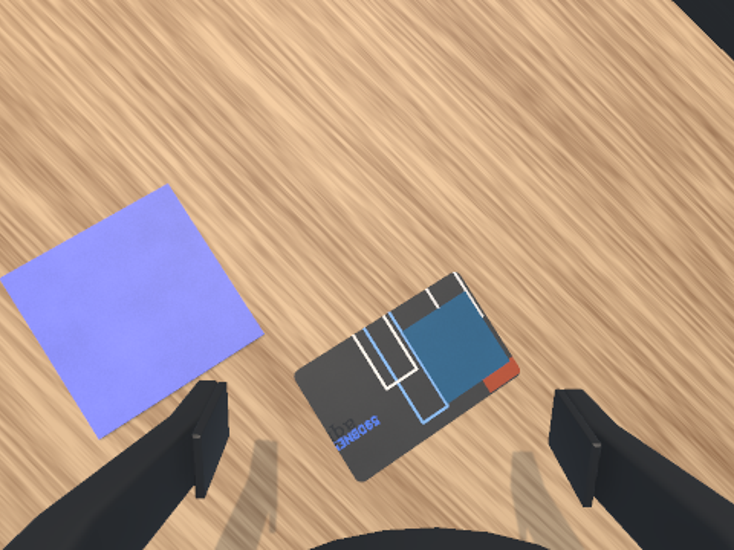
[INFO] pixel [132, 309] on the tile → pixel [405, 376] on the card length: 11.7 centimetres
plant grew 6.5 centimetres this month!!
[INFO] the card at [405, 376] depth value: 25.1 centimetres
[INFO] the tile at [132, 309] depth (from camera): 23.8 centimetres
